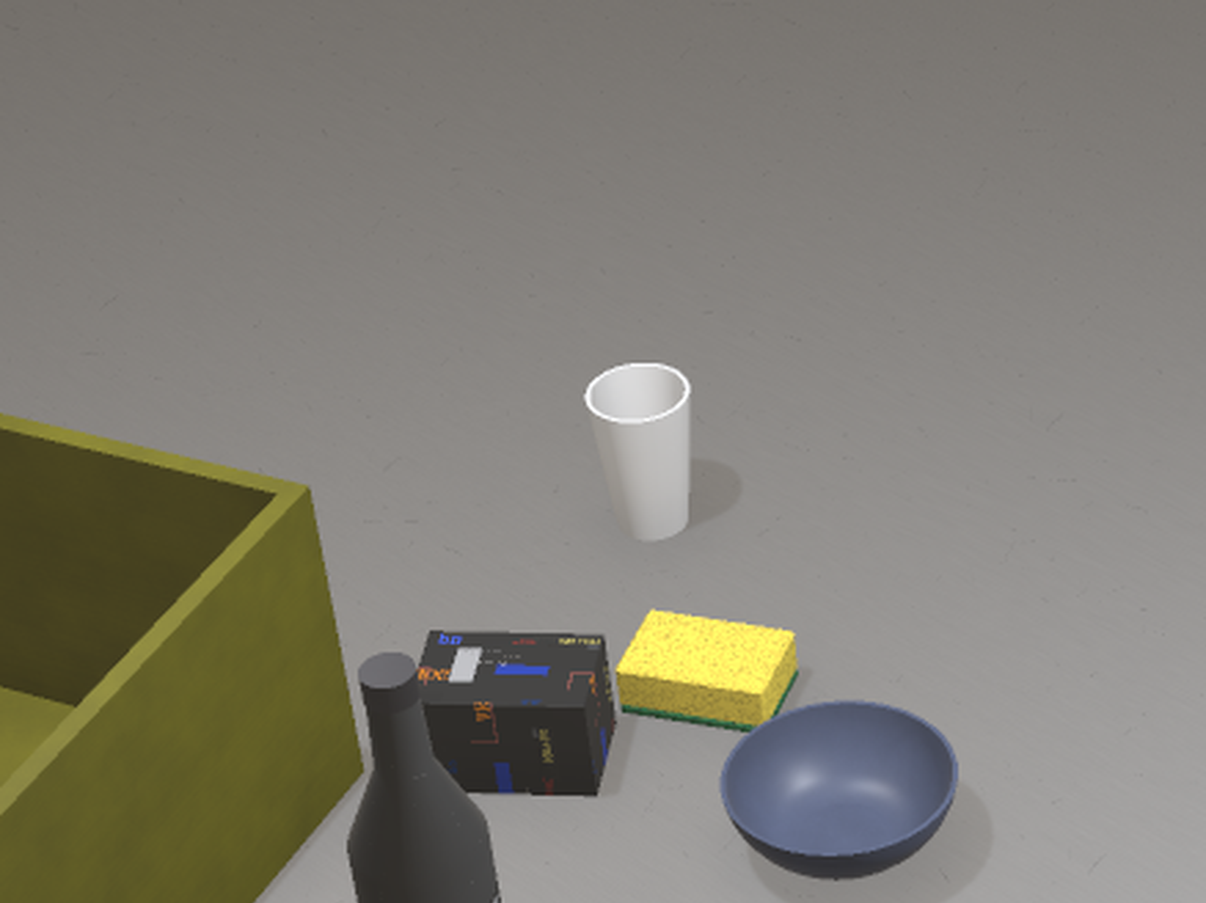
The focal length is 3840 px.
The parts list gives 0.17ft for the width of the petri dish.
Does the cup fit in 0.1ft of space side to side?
no
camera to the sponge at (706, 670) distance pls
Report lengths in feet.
7.8
